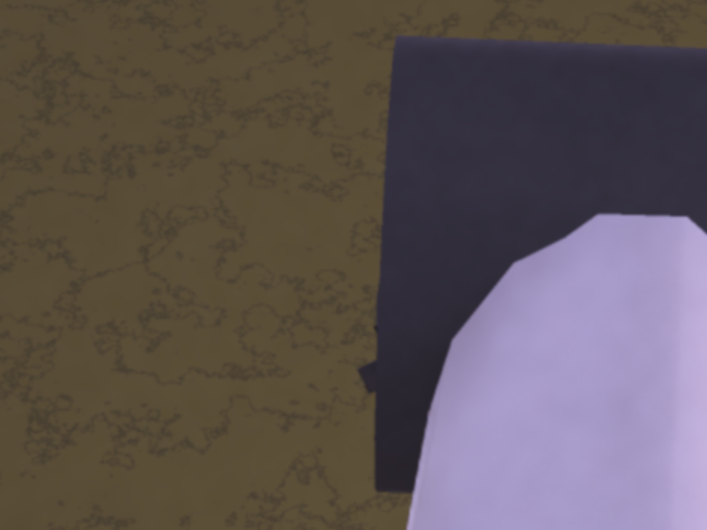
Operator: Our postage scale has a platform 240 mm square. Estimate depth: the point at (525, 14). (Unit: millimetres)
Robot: 2336 mm
